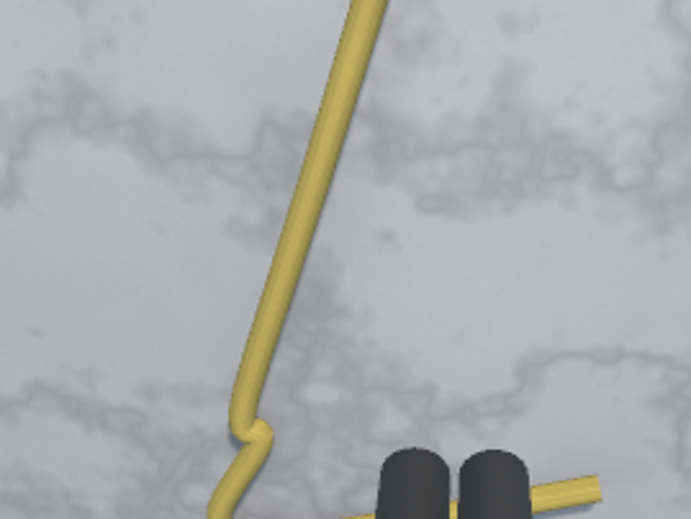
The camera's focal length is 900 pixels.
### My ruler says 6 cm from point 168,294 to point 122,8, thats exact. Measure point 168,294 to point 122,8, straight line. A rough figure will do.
A string stretched from point 168,294 to point 122,8 would measure 6 cm.

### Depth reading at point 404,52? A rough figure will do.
The range from the camera to point 404,52 is 17 cm.

